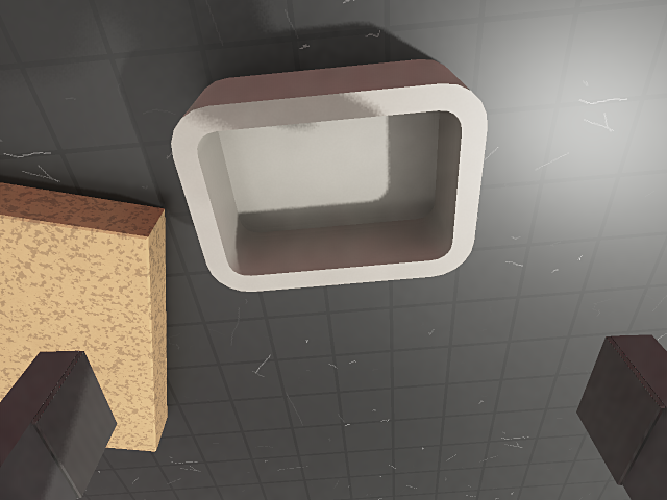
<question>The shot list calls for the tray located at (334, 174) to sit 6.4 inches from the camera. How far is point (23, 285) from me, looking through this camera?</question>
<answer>7.2 inches</answer>
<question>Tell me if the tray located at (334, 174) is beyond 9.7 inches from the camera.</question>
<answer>Nope</answer>
